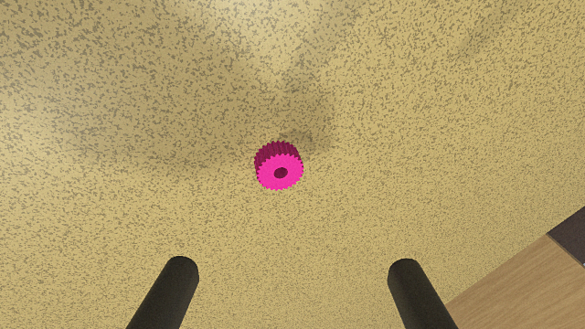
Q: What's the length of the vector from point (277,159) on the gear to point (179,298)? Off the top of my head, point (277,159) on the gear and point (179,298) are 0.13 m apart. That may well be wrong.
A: 0.107 m
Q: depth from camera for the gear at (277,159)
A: 0.189 m
